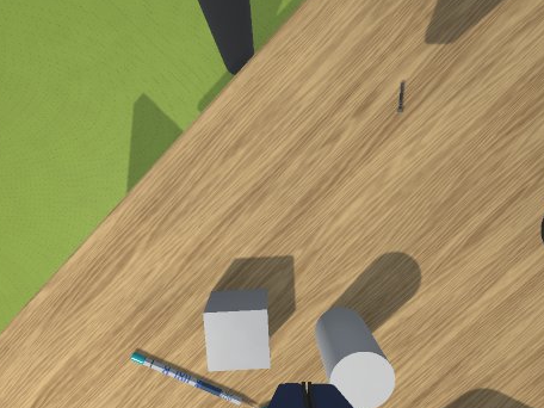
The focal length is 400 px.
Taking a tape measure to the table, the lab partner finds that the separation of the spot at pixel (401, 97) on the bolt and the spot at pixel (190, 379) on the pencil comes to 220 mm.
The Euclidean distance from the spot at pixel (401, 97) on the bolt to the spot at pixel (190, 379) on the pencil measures 220 mm.
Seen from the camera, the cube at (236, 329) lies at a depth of 217 mm.
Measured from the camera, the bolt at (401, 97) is 237 mm away.
